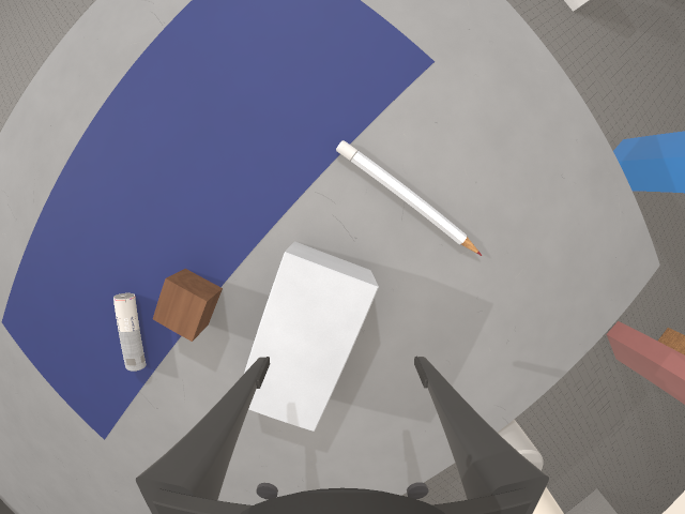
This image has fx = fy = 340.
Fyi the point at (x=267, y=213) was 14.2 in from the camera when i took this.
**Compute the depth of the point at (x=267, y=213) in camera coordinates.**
14.2 in.

